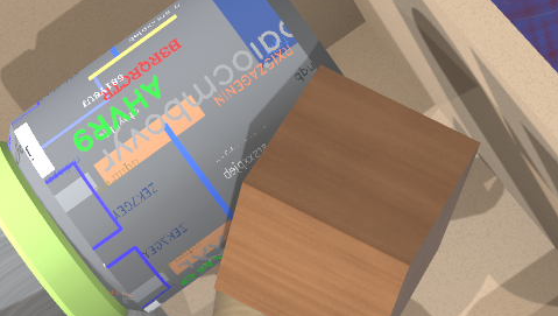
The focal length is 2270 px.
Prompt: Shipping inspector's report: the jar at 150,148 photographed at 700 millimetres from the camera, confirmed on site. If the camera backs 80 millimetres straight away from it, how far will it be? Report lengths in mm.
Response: 780 millimetres

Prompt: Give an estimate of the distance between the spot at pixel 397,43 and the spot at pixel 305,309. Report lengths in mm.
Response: 229 millimetres

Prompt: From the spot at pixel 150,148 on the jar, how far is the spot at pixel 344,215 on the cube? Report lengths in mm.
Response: 87 millimetres

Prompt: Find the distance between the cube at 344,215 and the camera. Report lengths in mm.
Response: 638 millimetres

